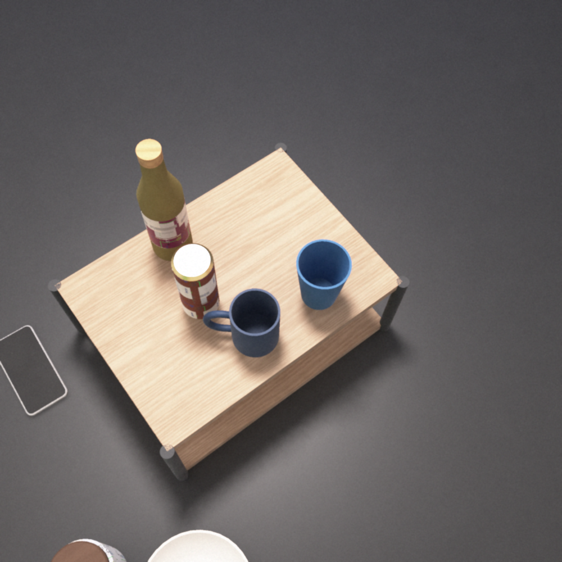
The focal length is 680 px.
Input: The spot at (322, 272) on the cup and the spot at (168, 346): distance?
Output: Around 24 cm, point to point.
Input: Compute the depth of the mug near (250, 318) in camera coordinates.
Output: Close to 96 cm.
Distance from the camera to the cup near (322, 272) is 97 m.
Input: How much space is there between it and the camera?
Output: Roughly 97 cm. The 97 m figure must have the wrong number or unit.
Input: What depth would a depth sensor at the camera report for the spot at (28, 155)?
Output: 128 cm from the camera.
